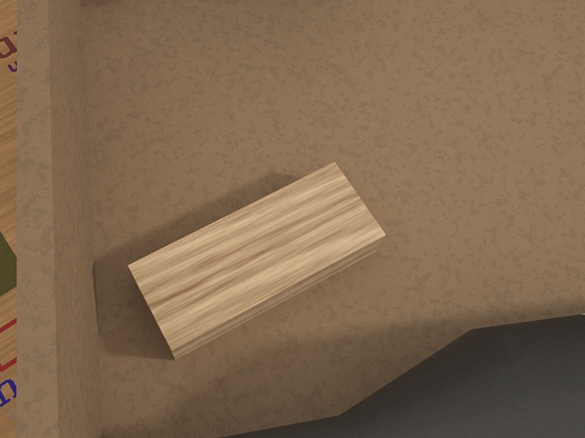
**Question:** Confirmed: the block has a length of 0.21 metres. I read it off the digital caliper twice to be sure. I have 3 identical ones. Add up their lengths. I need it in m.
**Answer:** That would be 0.63 metres.

